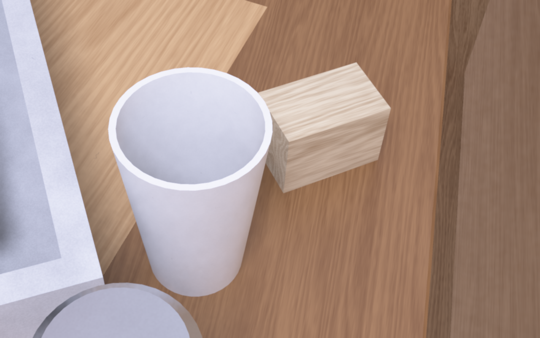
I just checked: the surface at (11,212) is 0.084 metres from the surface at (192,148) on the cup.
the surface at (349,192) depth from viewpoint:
0.338 metres
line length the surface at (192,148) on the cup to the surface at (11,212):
0.084 metres
